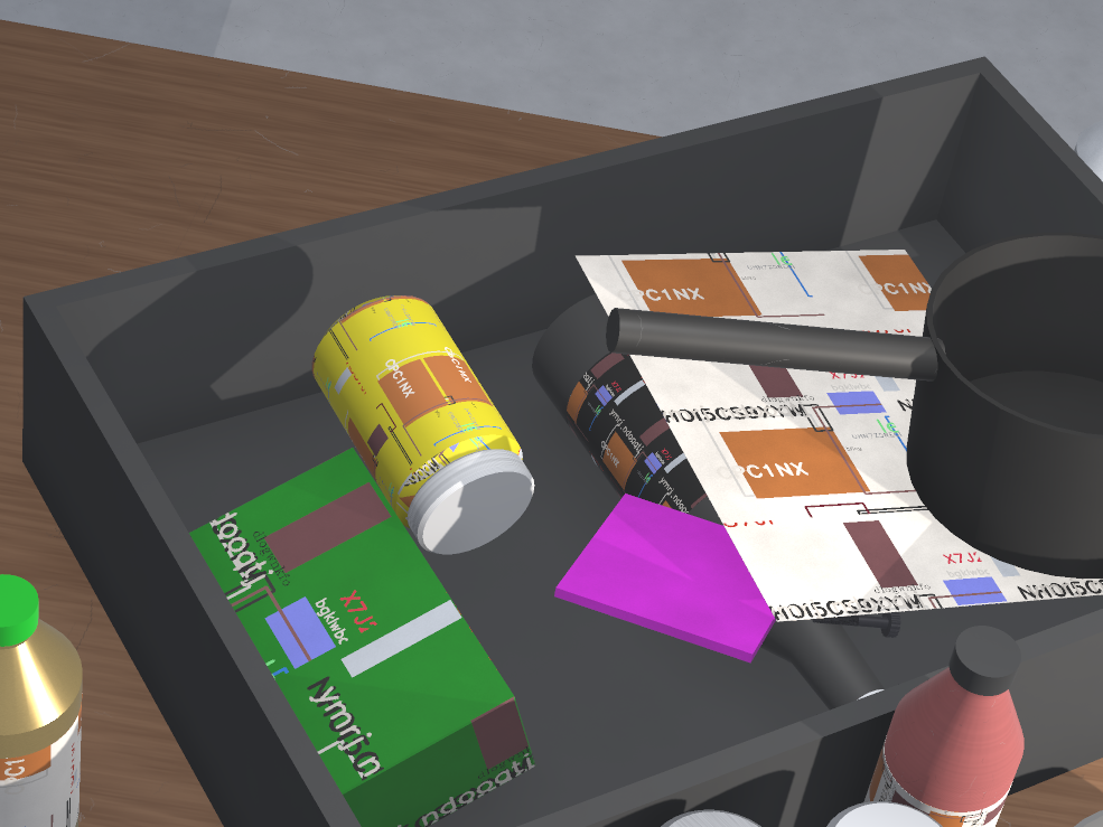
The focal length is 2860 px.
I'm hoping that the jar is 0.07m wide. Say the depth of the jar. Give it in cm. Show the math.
Actual size ≈ 6.8 cm
Opposite edges: (364, 460), (482, 386)
Size in pixels = √((482 - 364)² + (460 - 386)²) = 139 px
Depth = focal length × actual size / size in pixels = 2860 × 6.8 / 139 = 139.9 cm
